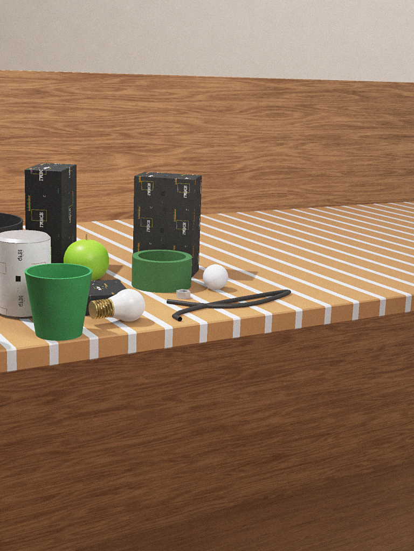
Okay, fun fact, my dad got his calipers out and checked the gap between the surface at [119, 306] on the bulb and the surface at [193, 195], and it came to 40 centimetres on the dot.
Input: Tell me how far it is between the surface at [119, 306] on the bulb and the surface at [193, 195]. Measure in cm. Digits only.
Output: 40
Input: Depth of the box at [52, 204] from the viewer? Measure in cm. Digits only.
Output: 175.6
